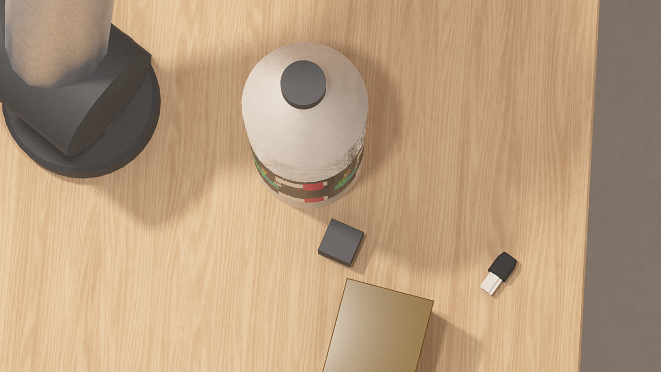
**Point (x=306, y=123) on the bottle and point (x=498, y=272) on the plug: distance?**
roughly 0.31 metres

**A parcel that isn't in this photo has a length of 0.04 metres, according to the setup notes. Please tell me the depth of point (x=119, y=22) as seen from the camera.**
roughly 1.58 metres

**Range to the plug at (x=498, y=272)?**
roughly 1.54 metres

